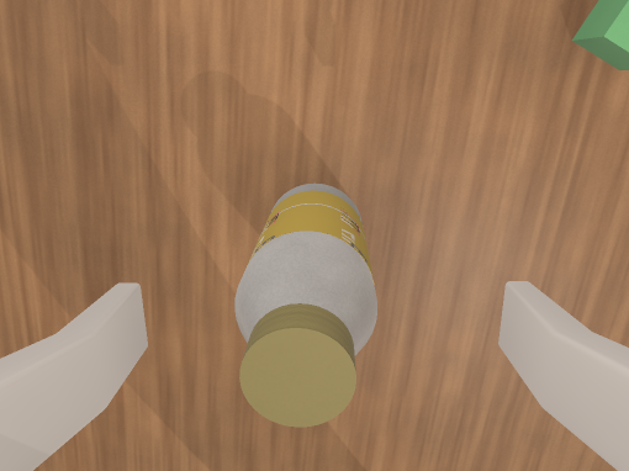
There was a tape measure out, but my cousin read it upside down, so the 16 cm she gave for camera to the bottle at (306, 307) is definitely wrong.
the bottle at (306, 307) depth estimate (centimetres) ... 12.7
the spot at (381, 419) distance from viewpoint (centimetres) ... 27.3
